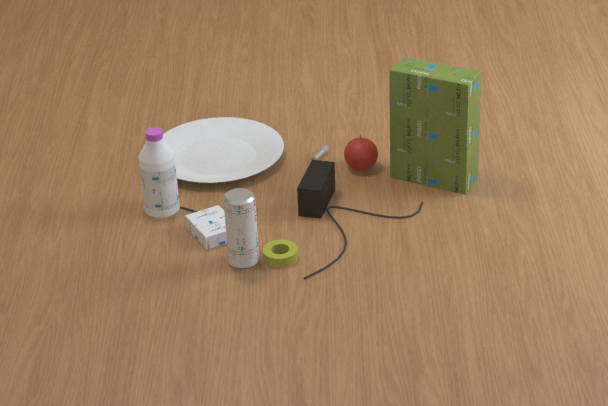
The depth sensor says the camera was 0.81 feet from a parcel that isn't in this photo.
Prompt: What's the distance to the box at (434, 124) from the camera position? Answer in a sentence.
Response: The distance between the lens and the box at (434, 124) is 8.3 feet.

